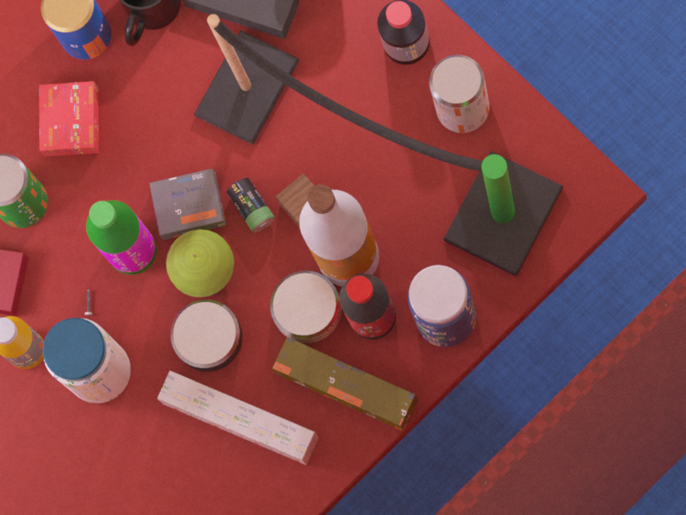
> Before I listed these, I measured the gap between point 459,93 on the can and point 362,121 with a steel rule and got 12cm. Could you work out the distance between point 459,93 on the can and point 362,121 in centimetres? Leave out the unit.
12
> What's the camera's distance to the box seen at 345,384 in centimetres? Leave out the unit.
309
